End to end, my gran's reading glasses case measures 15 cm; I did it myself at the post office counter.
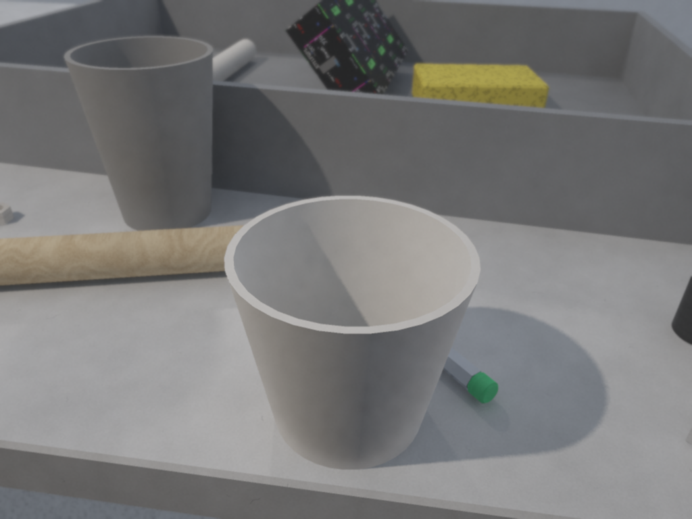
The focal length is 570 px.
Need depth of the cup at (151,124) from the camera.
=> 31.3 cm
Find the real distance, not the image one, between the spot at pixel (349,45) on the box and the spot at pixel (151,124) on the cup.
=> 24.7 cm
